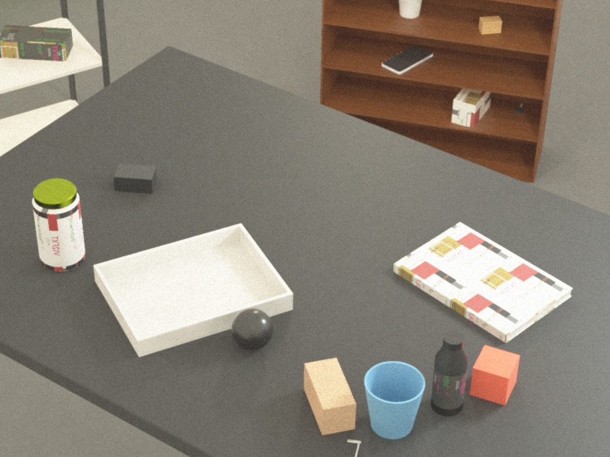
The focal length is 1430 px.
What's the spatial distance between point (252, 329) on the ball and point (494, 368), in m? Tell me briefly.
Straight line: 0.38 m.
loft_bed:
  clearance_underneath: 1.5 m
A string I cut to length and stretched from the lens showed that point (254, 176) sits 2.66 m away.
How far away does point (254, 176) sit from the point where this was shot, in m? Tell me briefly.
Depth: 2.66 m.
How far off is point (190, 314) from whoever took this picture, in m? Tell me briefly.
Depth: 2.35 m.
